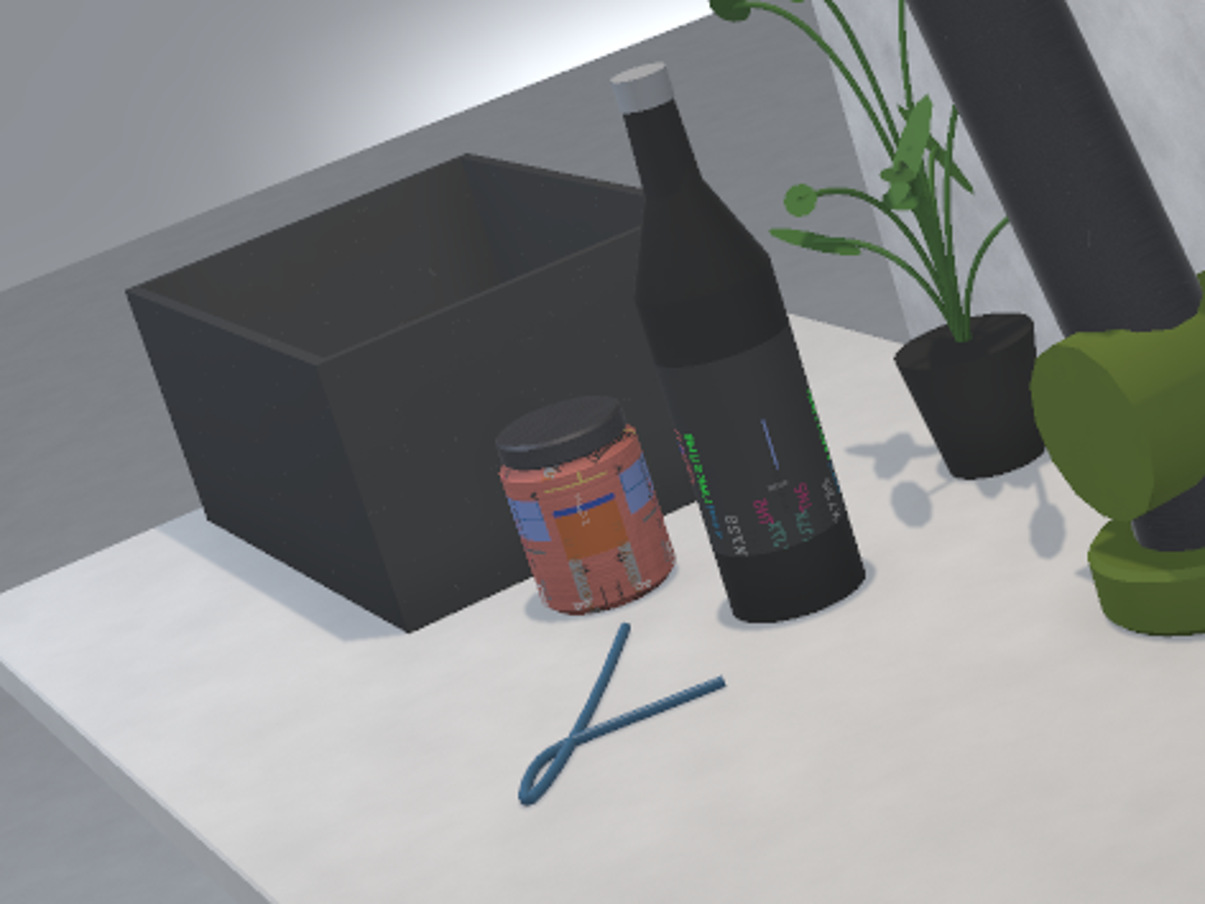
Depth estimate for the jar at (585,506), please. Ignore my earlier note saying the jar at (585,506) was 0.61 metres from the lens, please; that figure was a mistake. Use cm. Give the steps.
Actual size ~ 7.7 cm
Edges: (520, 527), (651, 483)
Size in pixels = sqrt((651 - 520)**2 + (527 - 483)**2) = 138 px
Focal length ~ 3300 px
Distance = focal length * actual size / size in pixels = 3300 * 7.7 / 138 = 184.1 cm
